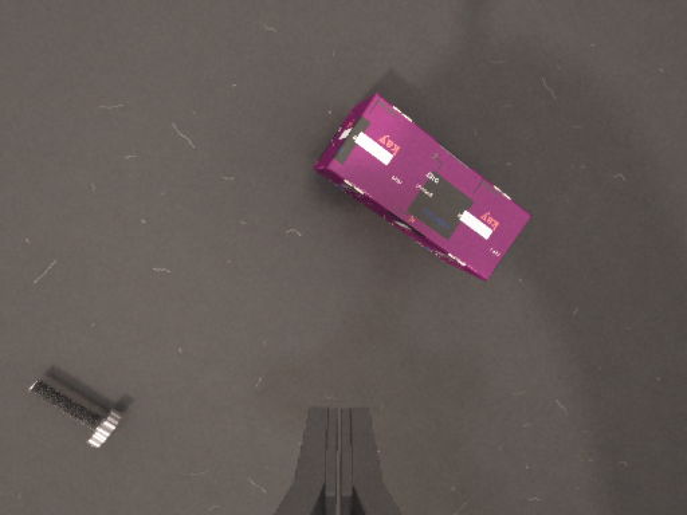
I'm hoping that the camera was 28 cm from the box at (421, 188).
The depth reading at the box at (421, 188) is 21 cm.
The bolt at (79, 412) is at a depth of 23 cm.
